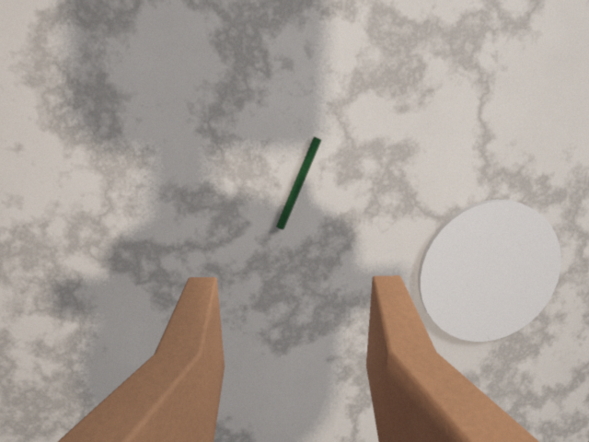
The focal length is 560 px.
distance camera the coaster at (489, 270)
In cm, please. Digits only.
31.9
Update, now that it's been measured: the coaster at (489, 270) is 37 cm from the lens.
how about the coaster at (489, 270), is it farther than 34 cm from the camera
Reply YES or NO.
YES.
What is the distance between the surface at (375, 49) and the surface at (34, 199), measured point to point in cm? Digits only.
21.1
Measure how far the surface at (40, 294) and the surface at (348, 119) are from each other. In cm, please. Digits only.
20.8
